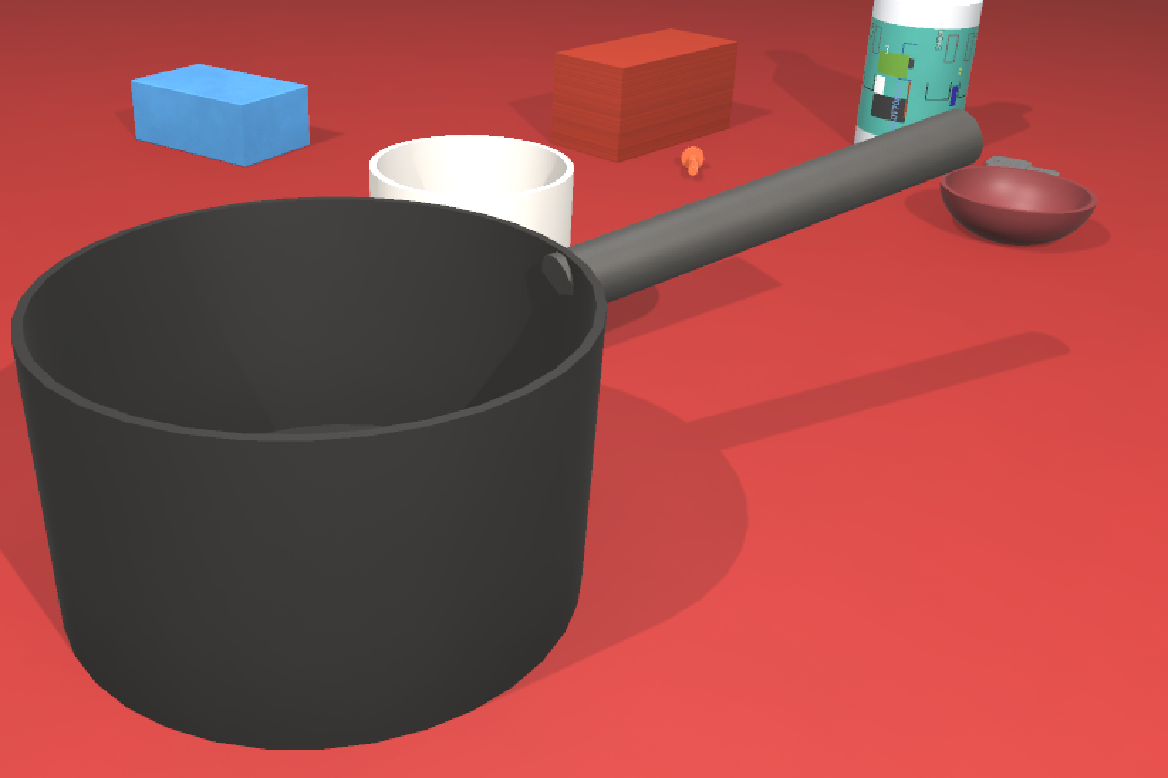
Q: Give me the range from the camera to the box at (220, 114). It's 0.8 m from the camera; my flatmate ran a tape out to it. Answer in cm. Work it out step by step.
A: Depth = 80.0 cm, as given
There's nothing to calculate: the depth is 80.0 cm.
